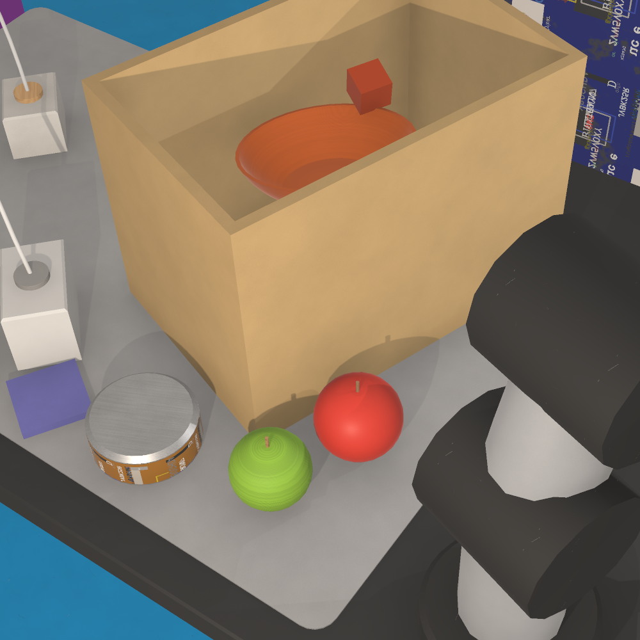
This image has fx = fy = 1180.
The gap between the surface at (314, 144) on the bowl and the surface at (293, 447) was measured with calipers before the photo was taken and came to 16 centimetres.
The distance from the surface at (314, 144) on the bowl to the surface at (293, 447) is 16 centimetres.
